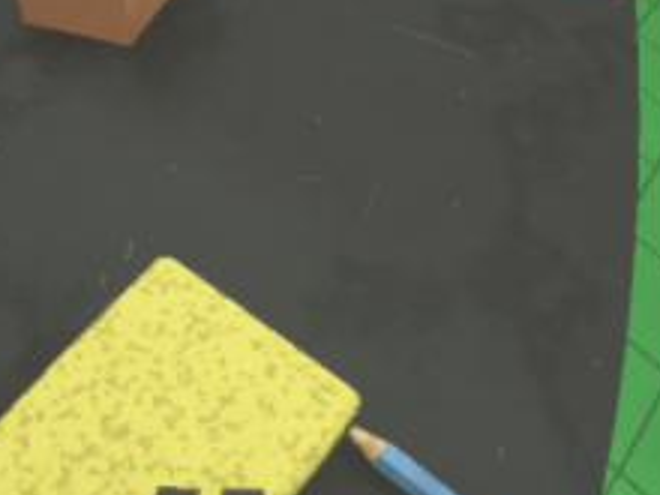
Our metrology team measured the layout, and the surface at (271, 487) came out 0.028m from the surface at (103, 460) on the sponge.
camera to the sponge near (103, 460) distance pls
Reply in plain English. The camera is separated from the sponge near (103, 460) by 0.104m.
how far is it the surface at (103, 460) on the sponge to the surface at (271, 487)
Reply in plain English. Measured point to point, the surface at (103, 460) on the sponge and the surface at (271, 487) are 0.028m apart.
